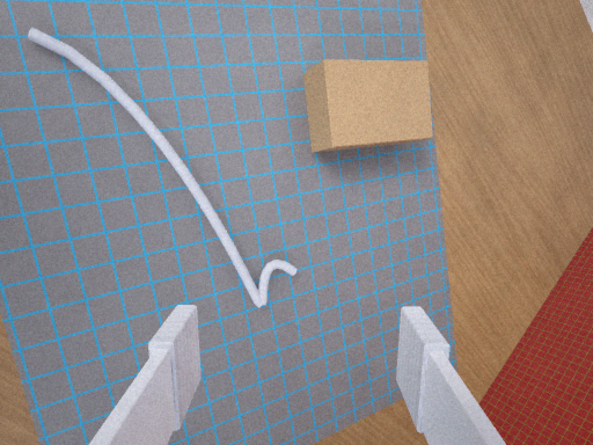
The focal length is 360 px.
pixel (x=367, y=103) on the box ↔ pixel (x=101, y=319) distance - 23 cm.
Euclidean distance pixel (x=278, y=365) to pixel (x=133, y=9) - 26 cm.
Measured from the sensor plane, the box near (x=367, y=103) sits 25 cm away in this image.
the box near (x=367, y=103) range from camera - 25 cm.
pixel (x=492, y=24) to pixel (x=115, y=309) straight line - 40 cm.
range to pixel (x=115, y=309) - 22 cm.
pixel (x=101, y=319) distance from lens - 22 cm.
